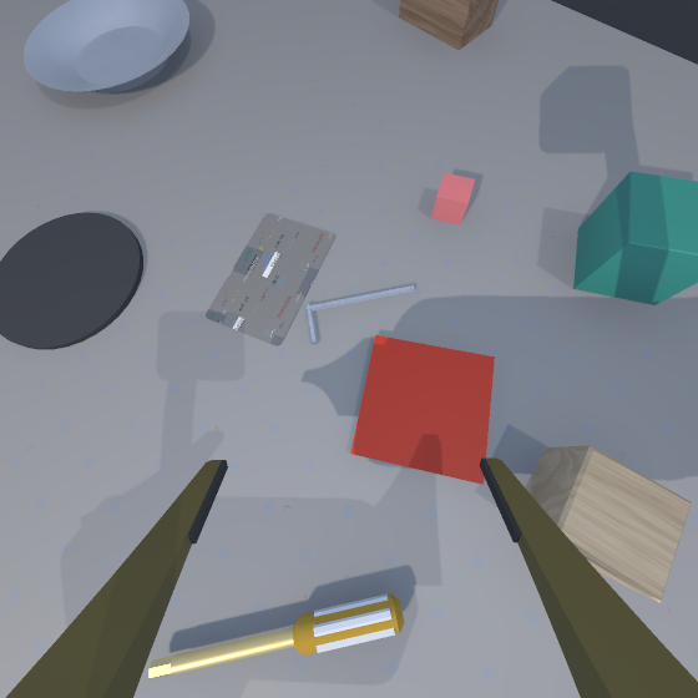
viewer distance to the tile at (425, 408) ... 17.4 cm
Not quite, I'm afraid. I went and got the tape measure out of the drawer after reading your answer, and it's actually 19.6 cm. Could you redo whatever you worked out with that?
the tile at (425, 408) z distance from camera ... 19.6 cm
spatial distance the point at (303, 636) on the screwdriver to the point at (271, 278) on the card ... 20.9 cm
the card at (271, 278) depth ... 23.7 cm
